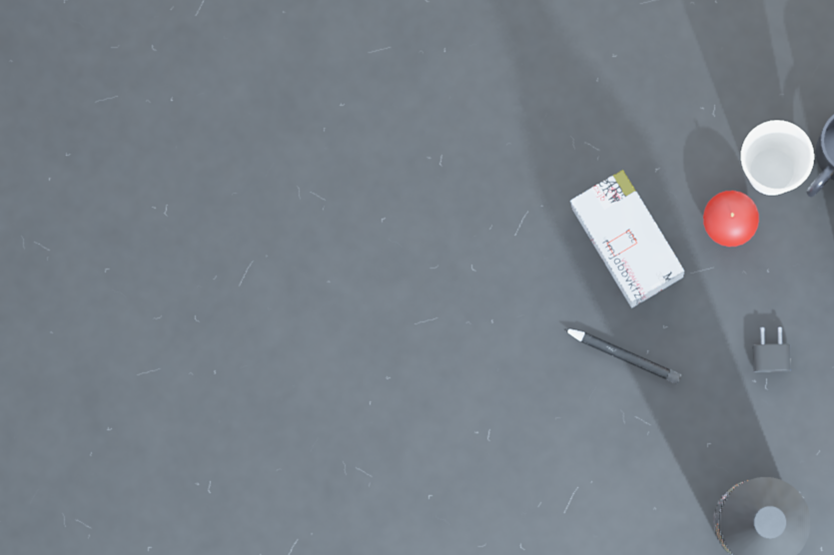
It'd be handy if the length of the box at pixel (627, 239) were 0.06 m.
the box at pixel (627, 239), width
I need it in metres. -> 0.07
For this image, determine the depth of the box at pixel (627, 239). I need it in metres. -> 2.53
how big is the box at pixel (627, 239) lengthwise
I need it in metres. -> 0.13
